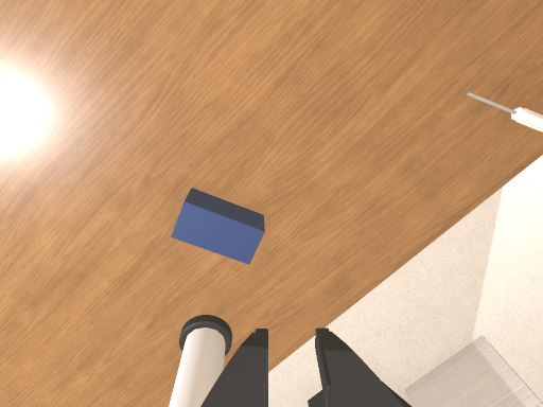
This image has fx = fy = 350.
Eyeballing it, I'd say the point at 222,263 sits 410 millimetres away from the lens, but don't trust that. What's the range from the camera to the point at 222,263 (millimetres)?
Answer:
It's about 562 millimetres away.
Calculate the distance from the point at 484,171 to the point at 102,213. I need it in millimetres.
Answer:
About 585 millimetres.
